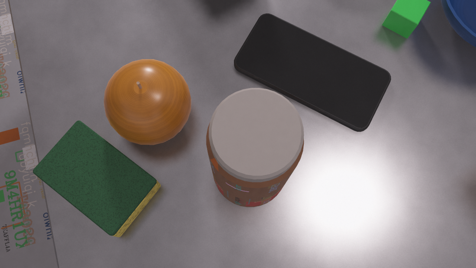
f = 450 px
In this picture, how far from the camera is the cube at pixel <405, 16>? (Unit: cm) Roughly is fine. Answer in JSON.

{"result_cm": 44}

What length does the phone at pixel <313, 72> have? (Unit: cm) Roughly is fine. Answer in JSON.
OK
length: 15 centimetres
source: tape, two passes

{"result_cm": 15}

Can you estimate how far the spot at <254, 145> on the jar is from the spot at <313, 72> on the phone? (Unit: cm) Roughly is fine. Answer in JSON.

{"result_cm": 18}

